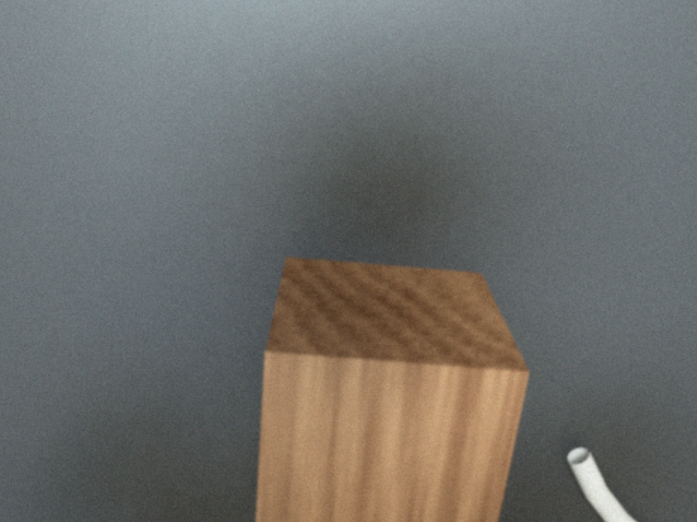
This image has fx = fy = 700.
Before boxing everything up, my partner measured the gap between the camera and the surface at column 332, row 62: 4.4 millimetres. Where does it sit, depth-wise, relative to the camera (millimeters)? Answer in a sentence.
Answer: It looks closer to 141 millimetres, so I'd double-check that 4.4 millimetres.
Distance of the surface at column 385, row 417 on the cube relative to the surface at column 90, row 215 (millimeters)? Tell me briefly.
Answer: About 79 millimetres, straight-line.
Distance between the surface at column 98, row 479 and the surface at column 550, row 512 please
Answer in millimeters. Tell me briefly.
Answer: ~117 millimetres
